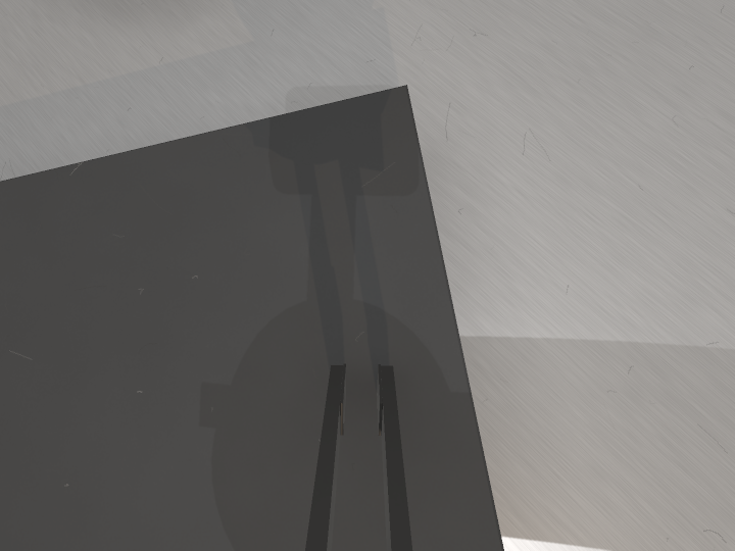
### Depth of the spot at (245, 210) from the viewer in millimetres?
128 mm

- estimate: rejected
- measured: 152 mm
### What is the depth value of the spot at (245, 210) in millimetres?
152 mm

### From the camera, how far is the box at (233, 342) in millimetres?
144 mm

